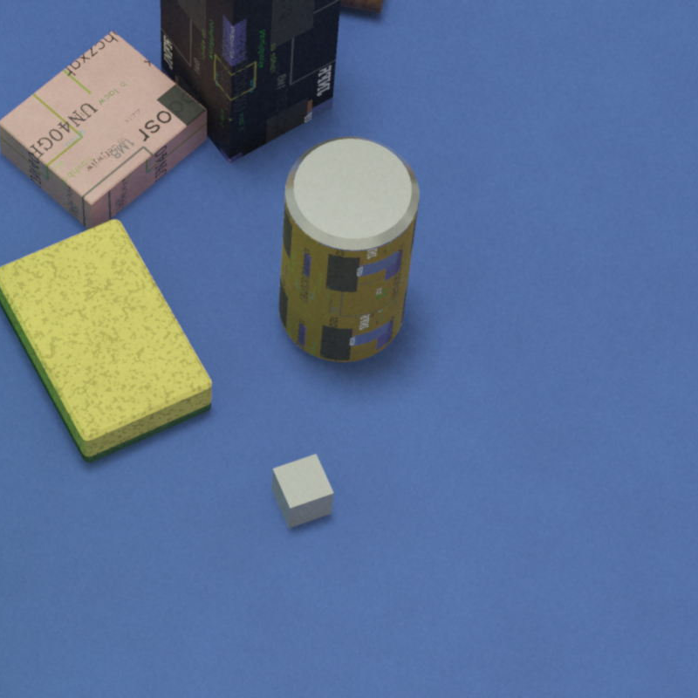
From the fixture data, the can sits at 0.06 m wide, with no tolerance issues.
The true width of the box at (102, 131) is 0.08 m.
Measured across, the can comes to 0.06 m.
